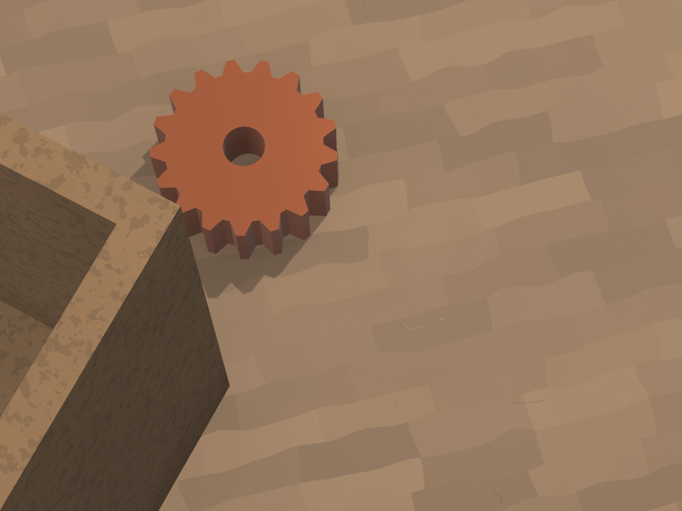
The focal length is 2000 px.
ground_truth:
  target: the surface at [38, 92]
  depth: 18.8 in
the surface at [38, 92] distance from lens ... 18.8 in
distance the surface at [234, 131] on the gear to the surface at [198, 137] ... 0.3 in
